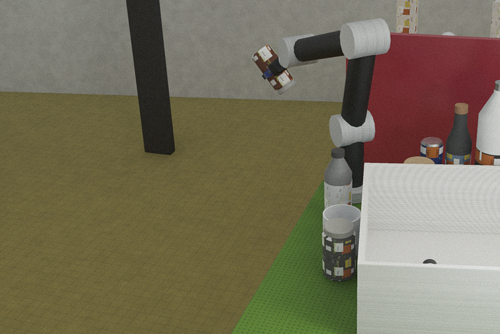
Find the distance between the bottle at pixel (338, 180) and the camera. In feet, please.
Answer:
5.8 feet, roughly.
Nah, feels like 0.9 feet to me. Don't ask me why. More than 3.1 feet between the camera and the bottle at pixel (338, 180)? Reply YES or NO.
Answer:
YES
